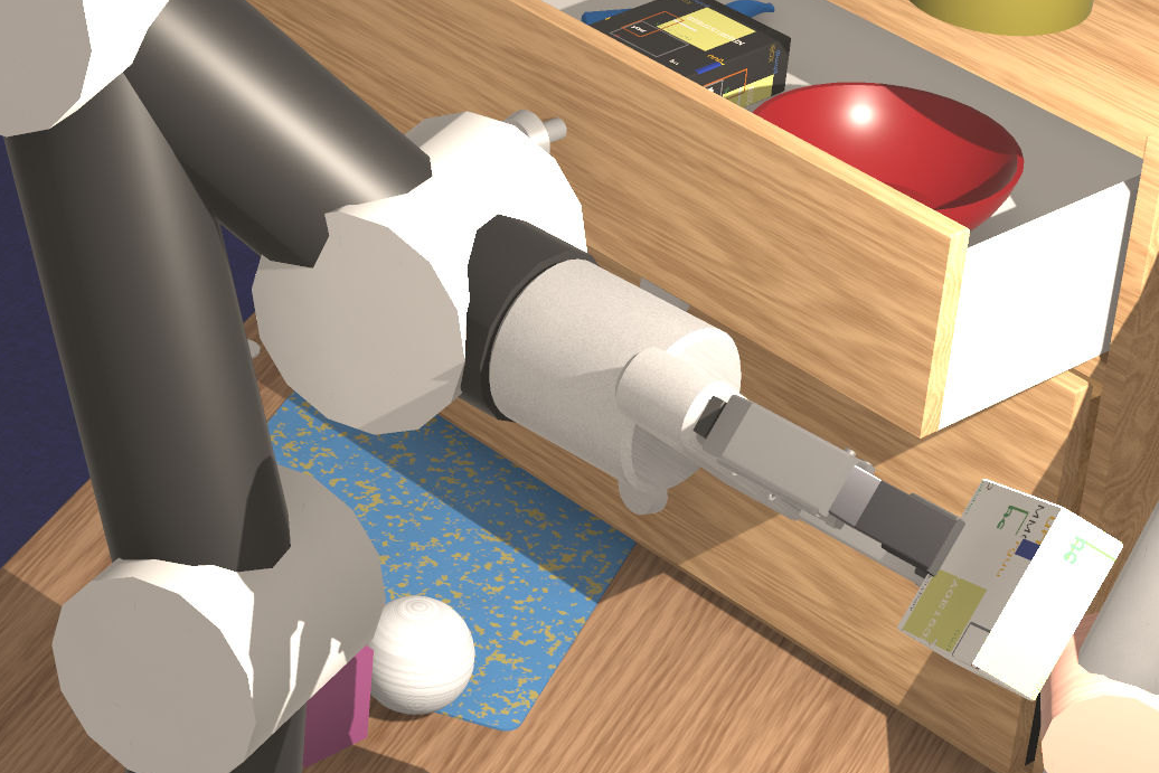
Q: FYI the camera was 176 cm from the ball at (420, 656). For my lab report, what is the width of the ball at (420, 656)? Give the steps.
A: Distance = 176.0 cm, as given
Endpoints: (374, 659), (474, 650)
Apparent size = √((474 - 374)² + (659 - 650)²) = 100 px
Focal length ≈ 4000 px
Actual size = distance × apparent size / focal length = 176.0 × 100 / 4000 = 4.4 cm
